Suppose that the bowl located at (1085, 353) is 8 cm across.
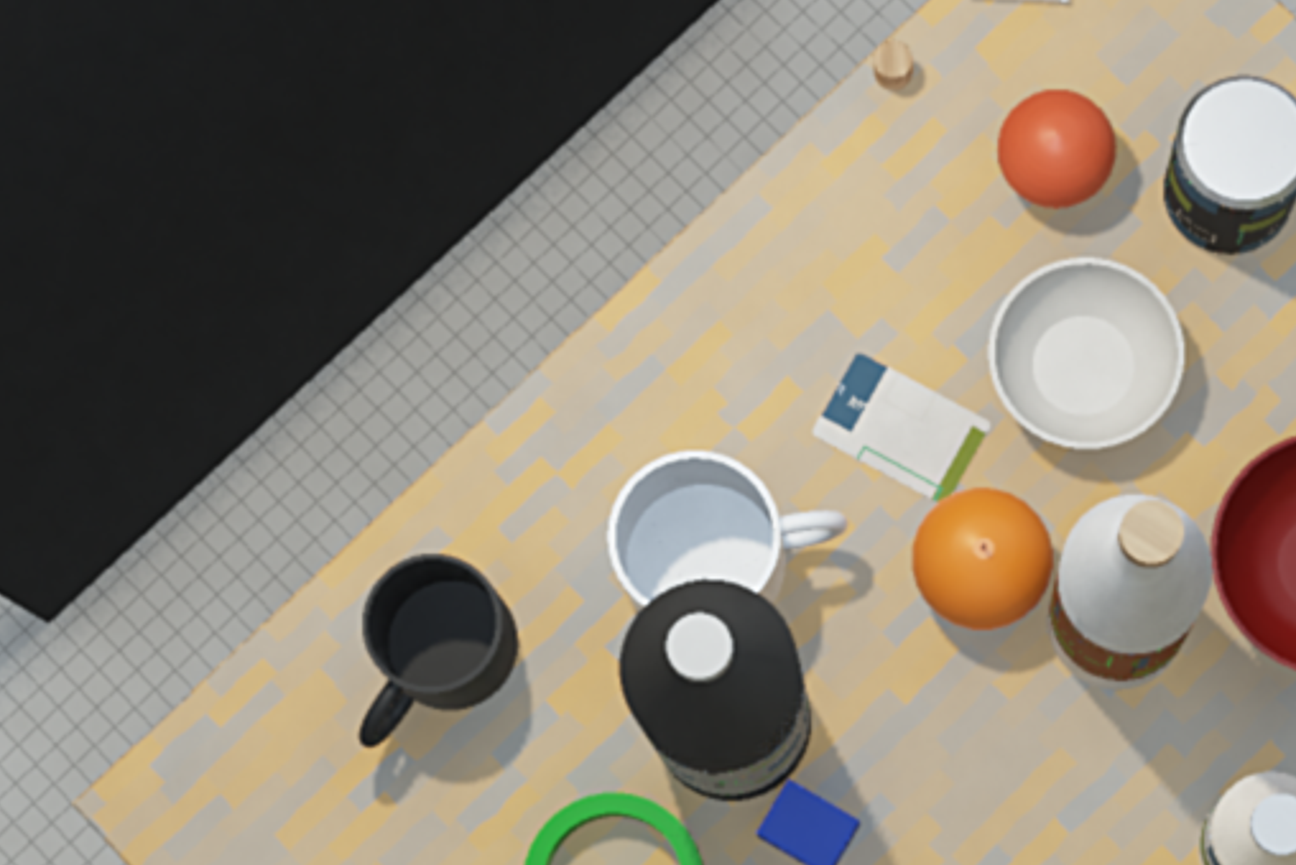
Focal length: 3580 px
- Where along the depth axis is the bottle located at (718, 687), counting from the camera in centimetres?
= 128
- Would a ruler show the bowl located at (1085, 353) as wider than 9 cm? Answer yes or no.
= No.
